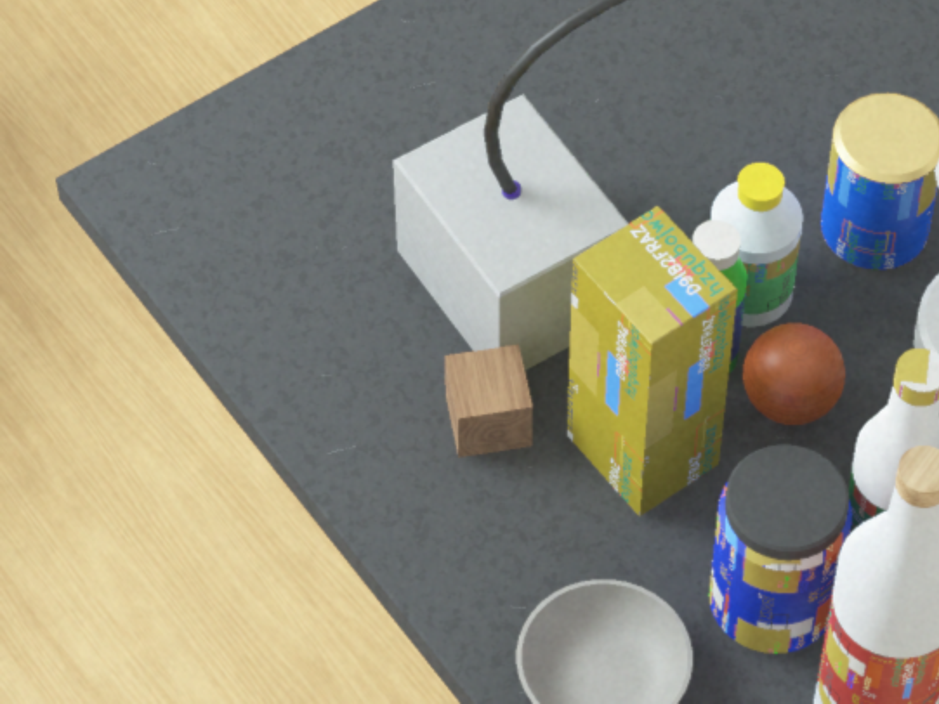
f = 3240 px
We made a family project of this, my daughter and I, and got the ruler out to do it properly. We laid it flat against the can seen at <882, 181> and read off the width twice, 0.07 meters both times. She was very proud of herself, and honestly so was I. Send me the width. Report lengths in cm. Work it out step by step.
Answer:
Actual size ≈ 7.0 cm (given)
No estimate is needed, so the answer is 7.0 cm.
